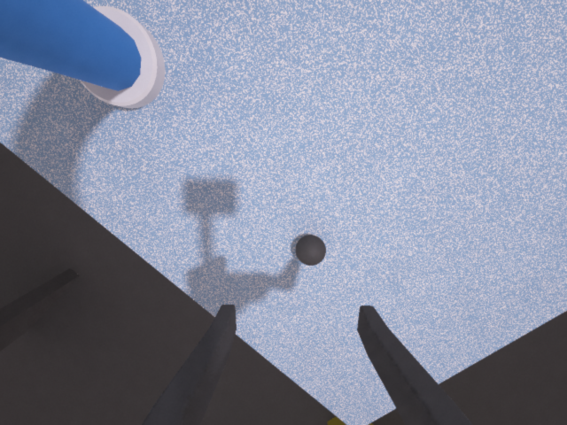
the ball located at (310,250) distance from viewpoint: 28 centimetres
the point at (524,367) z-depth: 130 centimetres
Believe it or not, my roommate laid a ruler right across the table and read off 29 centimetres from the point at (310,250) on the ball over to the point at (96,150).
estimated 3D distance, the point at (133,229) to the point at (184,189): 9 centimetres
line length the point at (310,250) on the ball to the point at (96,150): 29 centimetres
